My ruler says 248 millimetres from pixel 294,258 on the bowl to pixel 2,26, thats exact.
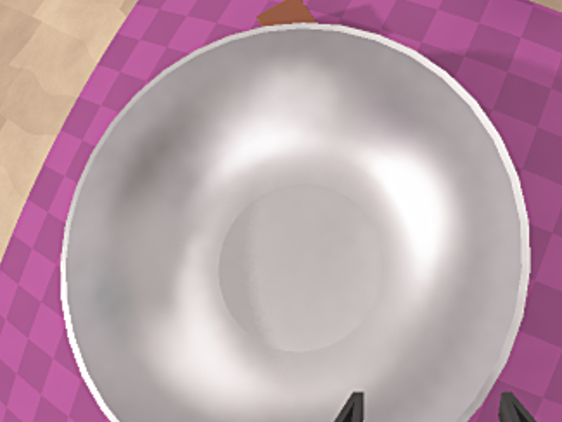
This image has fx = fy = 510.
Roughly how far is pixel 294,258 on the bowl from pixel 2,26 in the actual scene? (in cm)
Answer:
24.8
